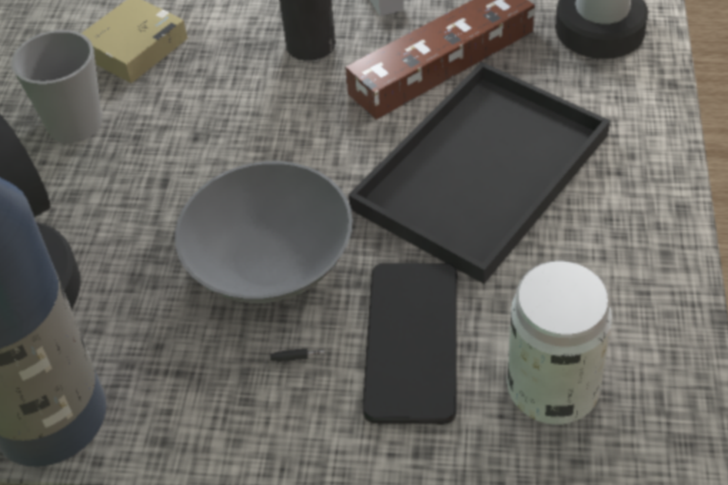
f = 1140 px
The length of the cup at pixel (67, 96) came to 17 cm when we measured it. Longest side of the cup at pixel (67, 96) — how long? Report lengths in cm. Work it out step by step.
Physical size = 17.0 cm, as given
So the length is 17.0 cm.
